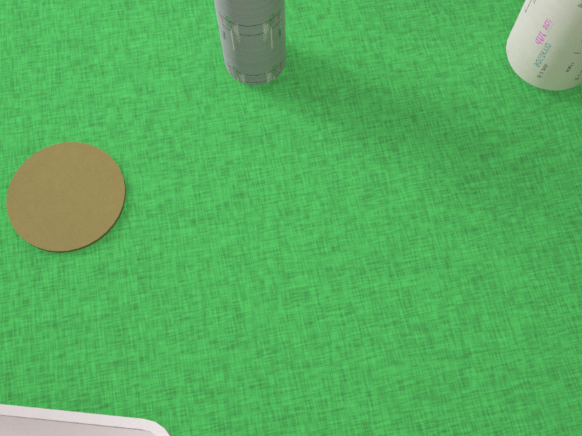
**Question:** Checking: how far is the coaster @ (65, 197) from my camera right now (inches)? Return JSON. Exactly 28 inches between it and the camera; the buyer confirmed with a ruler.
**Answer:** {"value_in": 28}

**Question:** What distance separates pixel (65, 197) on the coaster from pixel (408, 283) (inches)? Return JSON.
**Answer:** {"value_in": 13.5}

